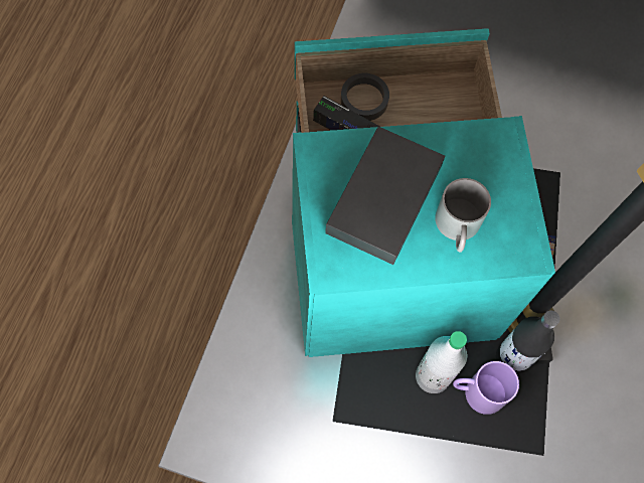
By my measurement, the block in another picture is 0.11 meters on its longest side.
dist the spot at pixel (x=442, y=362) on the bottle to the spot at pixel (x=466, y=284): 0.23 meters
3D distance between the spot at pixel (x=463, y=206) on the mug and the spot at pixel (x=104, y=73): 1.81 meters
